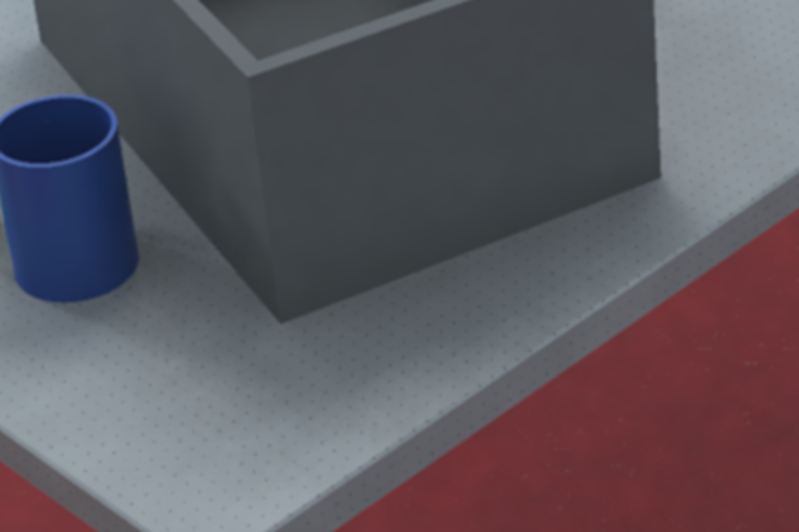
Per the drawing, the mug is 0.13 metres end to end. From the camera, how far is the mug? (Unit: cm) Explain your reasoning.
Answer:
Real span = 13.0 cm, as given
Endpoints: (46, 96), (80, 299)
Apparent span = √((80 − 46)² + (299 − 96)²) = 206 px
Focal length ≈ 2770 px
Depth = focal length × real span / apparent span = 2770 × 13.0 / 206 = 174.8 cm
